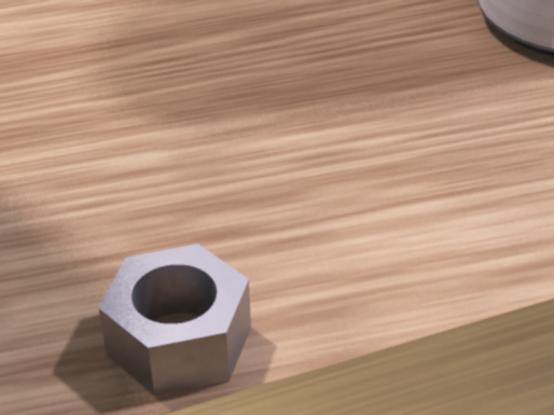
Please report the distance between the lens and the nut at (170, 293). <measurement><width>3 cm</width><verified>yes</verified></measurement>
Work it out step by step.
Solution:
True size ≈ 3.0 cm (as stated)
Edge pixels: (102, 333), (249, 305)
Apparent size = sqrt((249 - 102)^2 + (333 - 305)^2) = 150 px
Focal length ≈ 1240 px
Depth = focal length * true size / apparent size = 1240 * 3.0 / 150 = 24.8 cm
